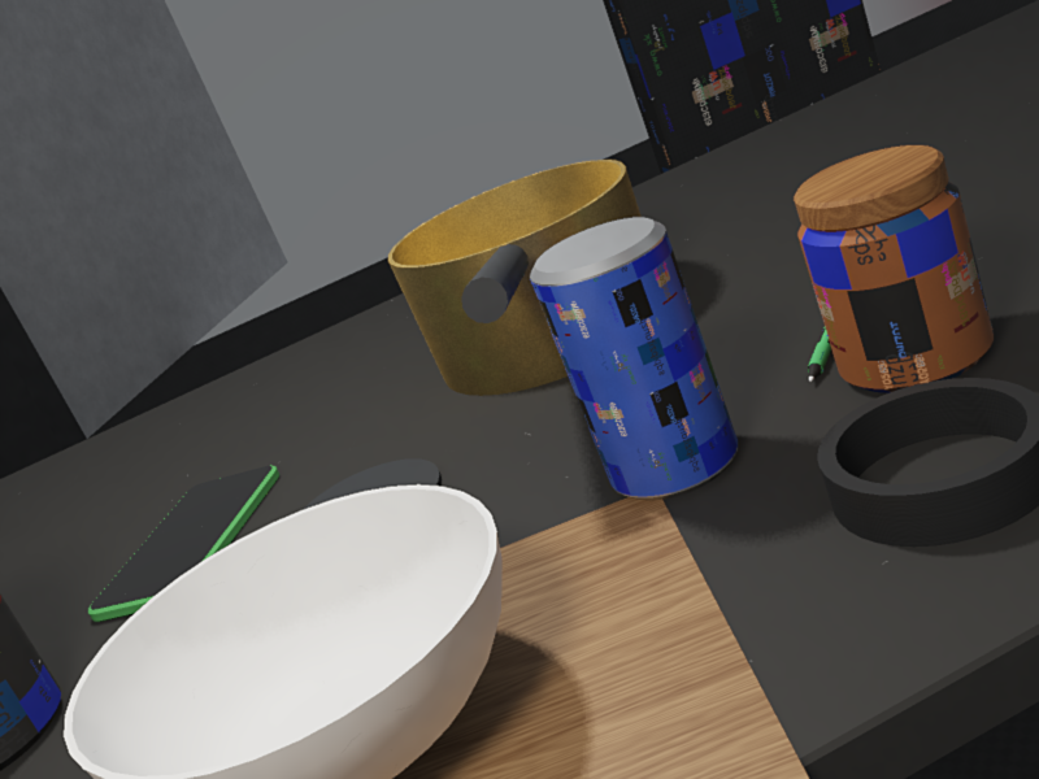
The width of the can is 6.3 centimeters.
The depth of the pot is 88 centimeters.
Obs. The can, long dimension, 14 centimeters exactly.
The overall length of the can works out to 14 centimeters.
